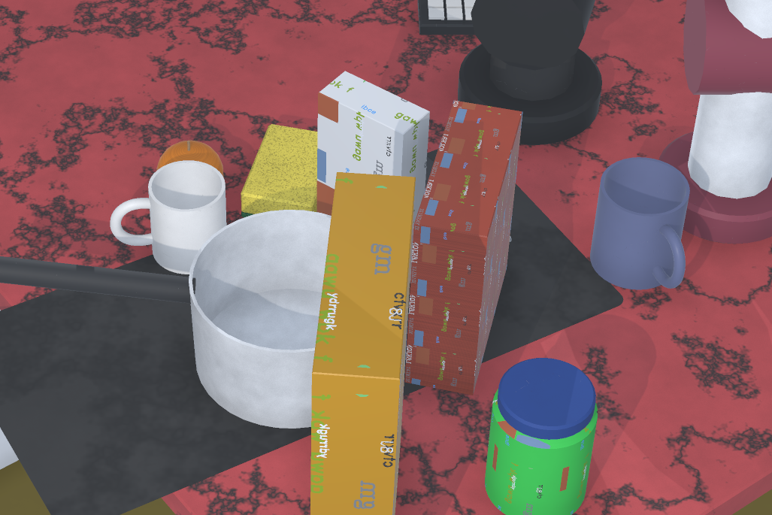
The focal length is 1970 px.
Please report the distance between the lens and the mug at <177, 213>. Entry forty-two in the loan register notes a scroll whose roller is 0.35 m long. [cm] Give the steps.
Physical span ≈ 7.0 cm
Endpoints: (148, 189), (210, 237)
Span in the image = √((210 − 148)² + (237 − 189)²) = 78 px
Distance = focal length × physical span / span in the image = 1970 × 7.0 / 78 = 176.8 cm
